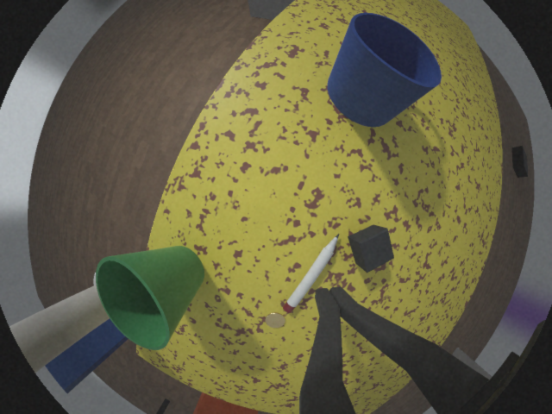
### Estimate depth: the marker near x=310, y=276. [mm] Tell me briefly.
Close to 167 mm.

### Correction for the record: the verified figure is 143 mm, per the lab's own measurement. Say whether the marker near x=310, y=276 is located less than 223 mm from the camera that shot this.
Yes

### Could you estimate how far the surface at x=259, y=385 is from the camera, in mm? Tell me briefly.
158 mm from the camera.

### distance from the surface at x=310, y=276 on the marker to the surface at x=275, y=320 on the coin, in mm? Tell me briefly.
Straight line: 60 mm.

